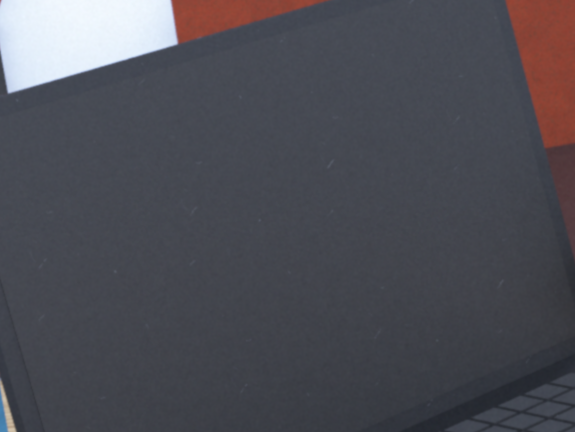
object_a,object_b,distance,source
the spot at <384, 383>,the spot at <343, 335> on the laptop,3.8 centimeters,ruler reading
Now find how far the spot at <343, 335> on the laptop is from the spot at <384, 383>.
3.8 centimeters.
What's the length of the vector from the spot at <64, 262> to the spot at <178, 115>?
10.7 centimeters.
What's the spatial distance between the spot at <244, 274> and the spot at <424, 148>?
14.7 centimeters.
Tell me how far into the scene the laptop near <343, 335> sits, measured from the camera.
135.5 centimeters.
